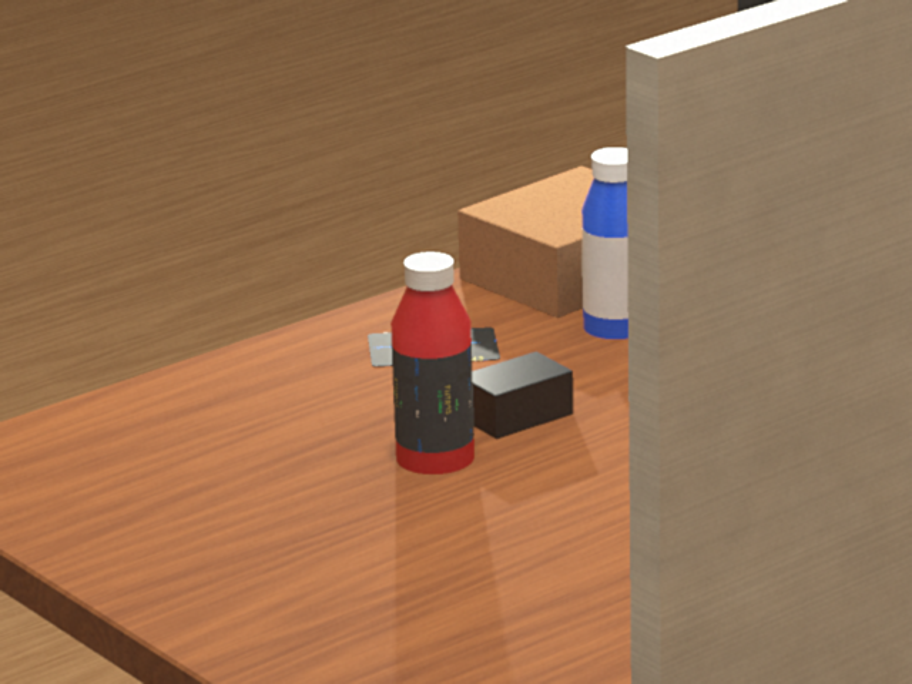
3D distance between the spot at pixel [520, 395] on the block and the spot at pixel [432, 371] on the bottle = 0.09 meters.
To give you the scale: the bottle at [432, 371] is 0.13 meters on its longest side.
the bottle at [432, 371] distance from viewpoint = 1.96 meters.
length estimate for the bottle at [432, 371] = 0.13 meters.
